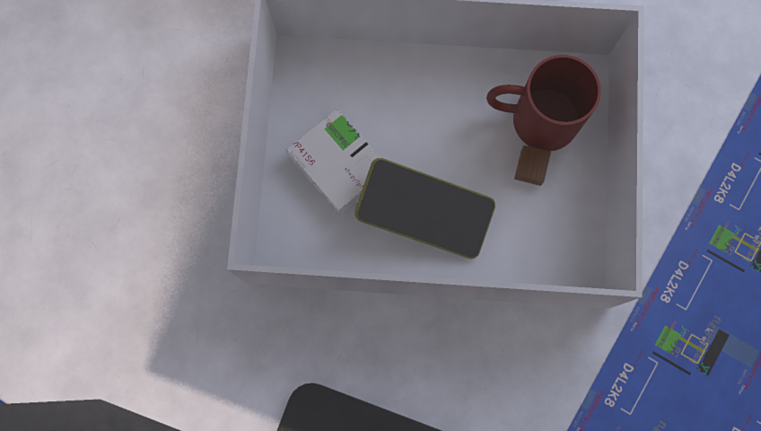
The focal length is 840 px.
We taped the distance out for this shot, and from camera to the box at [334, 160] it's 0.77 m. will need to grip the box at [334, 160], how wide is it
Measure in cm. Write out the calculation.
Depth ~ 77.0 cm (from the question)
Edge pixels: (312, 183), (364, 139)
Apparent size = sqrt((364 - 312)**2 + (183 - 139)**2) = 68 px
Actual size = depth * apparent size / focal length = 77.0 * 68 / 840 = 6.2 cm
